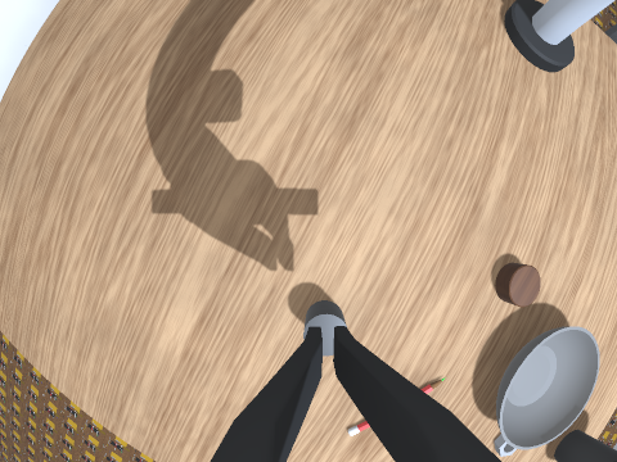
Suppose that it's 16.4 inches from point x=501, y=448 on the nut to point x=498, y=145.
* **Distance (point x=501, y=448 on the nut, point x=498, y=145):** 16.4 inches.
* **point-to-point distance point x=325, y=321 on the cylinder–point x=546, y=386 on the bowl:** 14.1 inches.
